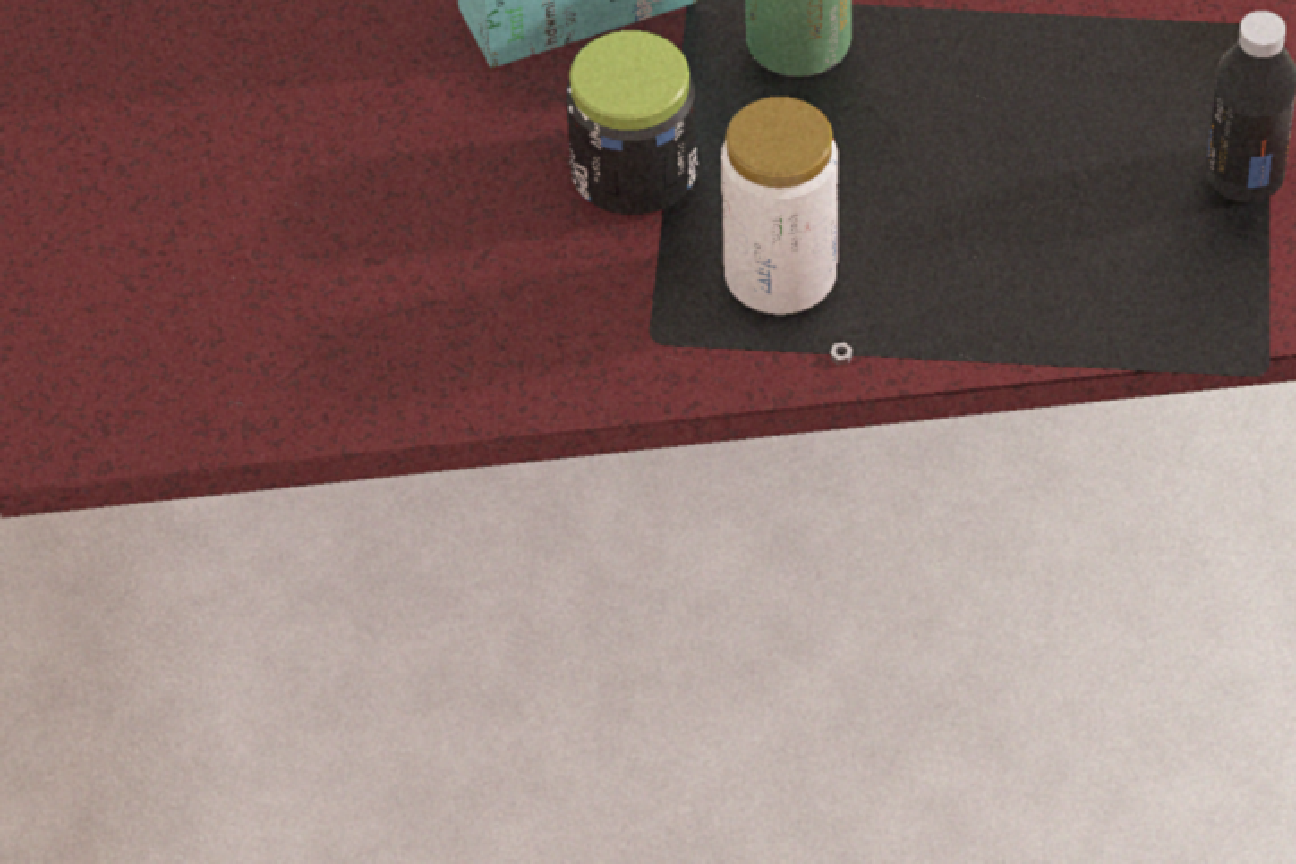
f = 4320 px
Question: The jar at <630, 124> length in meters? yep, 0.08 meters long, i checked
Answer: Along its longest axis, the jar at <630, 124> measures 0.08 meters.

